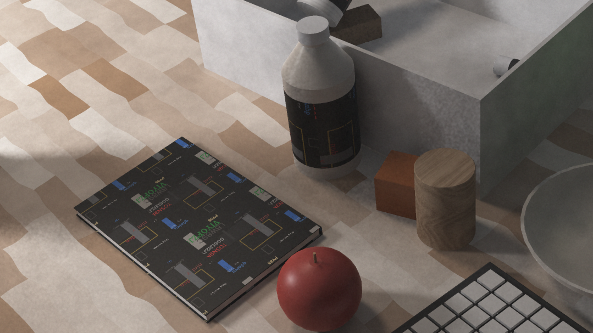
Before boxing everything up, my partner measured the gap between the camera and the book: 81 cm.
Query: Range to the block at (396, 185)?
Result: 78 cm
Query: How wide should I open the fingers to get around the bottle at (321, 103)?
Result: 6 cm
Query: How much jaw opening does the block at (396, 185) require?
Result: 3 cm
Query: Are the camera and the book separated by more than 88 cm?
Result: no
